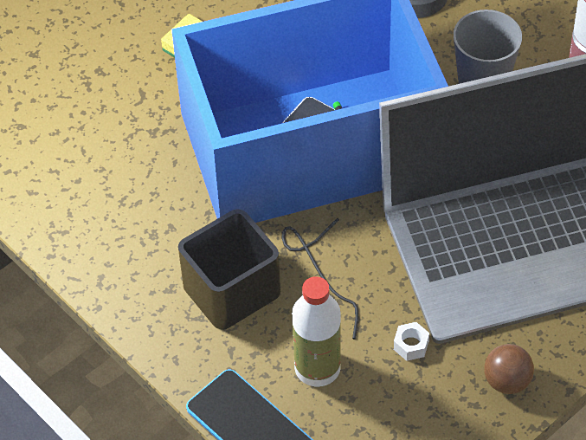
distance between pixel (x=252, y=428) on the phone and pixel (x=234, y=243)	0.25 metres
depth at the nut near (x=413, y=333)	2.23 metres
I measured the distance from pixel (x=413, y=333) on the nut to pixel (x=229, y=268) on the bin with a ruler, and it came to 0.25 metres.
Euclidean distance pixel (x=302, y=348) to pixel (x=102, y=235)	0.35 metres
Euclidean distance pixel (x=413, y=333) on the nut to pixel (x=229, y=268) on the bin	0.25 metres
